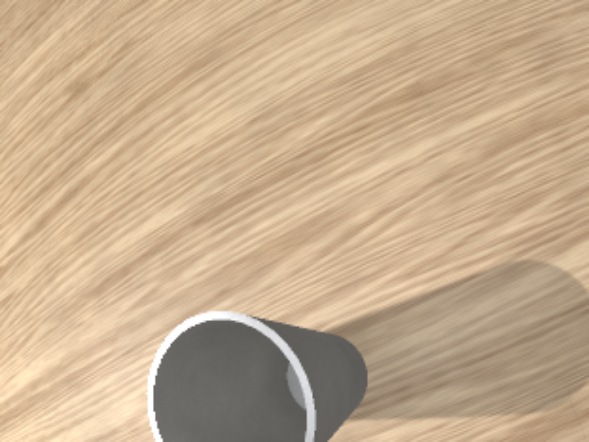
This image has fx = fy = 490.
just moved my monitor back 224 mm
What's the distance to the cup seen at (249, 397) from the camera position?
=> Around 239 mm.
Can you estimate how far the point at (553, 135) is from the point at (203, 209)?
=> Around 222 mm.
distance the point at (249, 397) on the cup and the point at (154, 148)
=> Around 199 mm.
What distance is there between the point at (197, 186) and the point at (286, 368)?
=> Around 135 mm.
